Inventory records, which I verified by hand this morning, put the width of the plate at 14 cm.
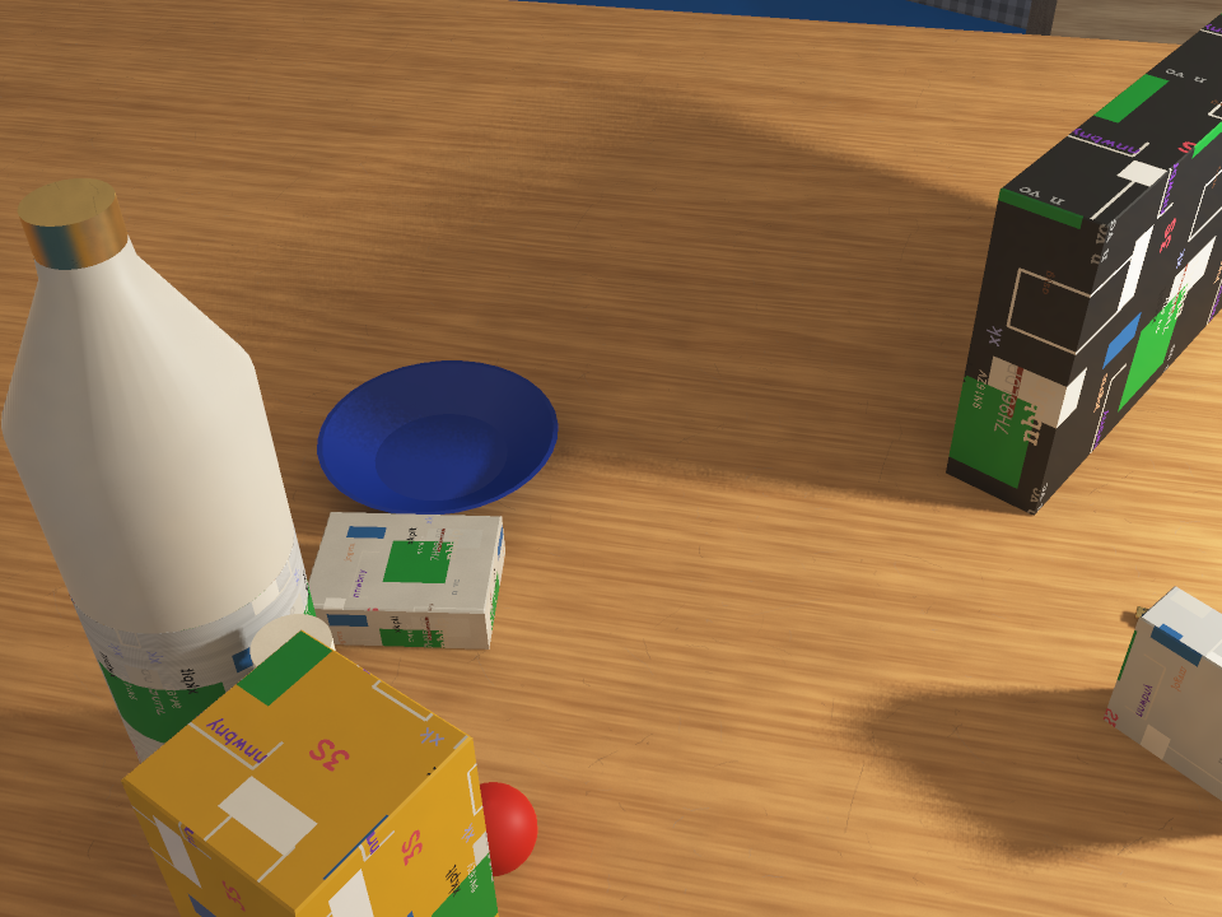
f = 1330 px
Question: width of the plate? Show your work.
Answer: Physical span = 14.0 cm, as given
Answer: 14.0 cm
